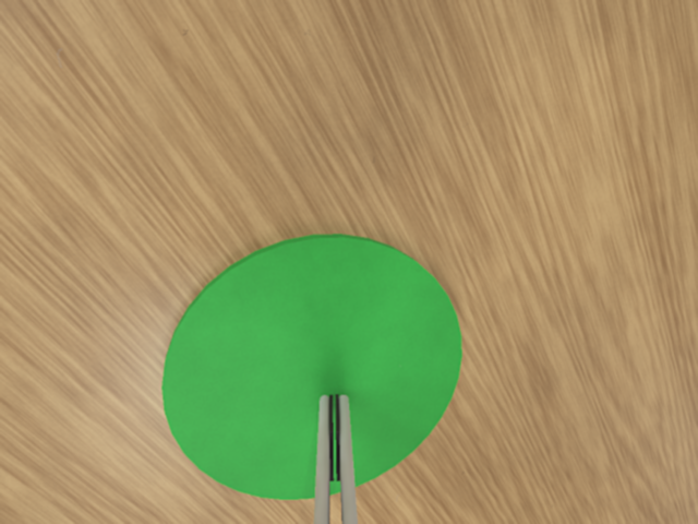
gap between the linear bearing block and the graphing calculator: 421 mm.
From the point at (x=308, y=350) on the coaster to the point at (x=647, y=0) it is 151 mm.
